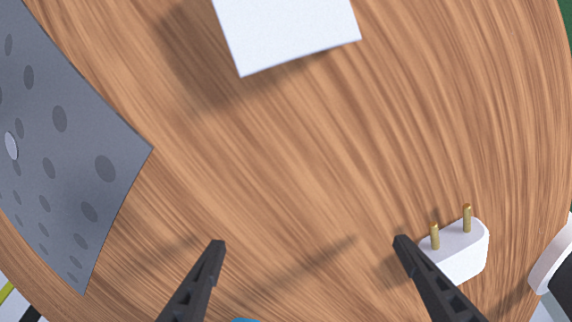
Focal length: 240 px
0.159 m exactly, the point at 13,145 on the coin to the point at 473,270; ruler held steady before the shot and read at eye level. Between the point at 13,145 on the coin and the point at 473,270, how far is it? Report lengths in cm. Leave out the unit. 15.9
